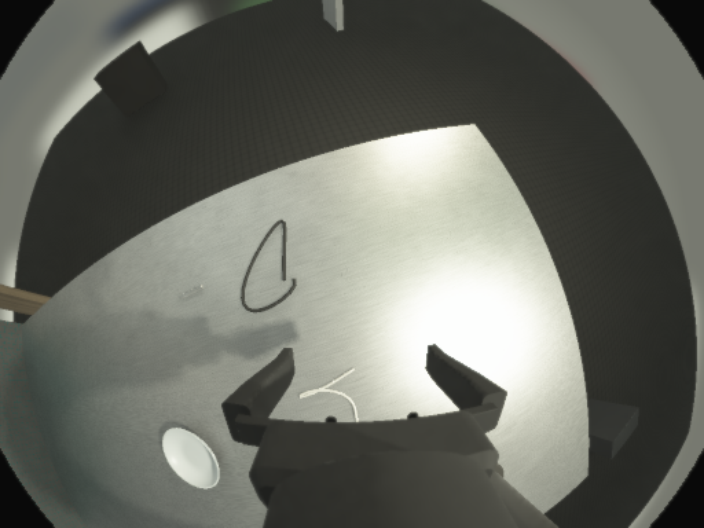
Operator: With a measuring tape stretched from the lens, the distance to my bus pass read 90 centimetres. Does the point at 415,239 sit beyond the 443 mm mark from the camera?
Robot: No
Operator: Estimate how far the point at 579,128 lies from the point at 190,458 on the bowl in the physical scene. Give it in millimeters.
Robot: 3084
